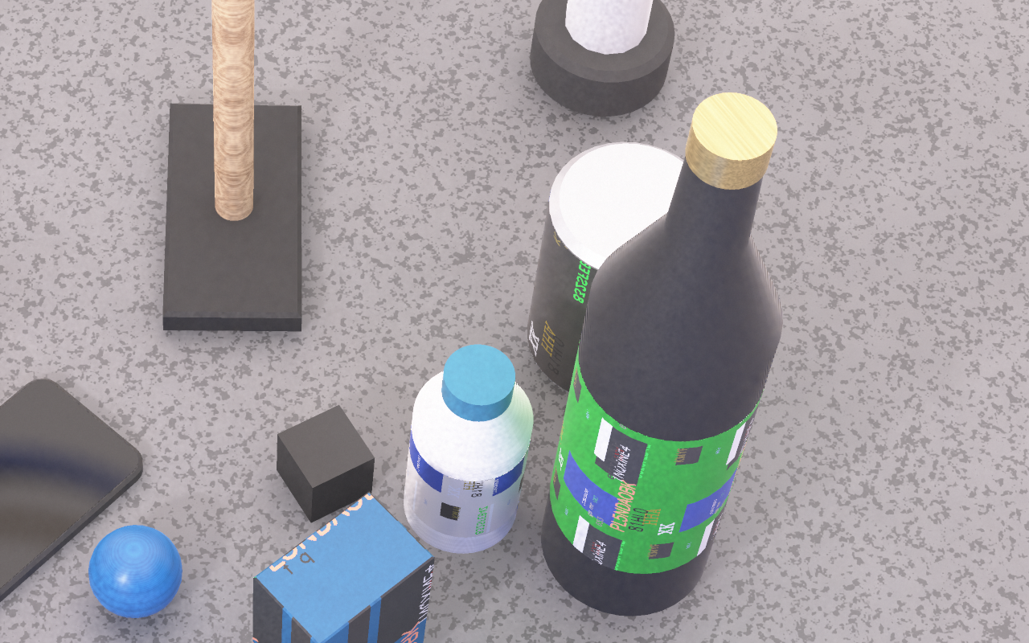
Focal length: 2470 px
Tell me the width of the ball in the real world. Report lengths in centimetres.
3.9

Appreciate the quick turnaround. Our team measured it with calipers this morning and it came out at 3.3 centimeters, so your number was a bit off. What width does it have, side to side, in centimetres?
3.3

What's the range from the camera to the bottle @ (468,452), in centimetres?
87.4

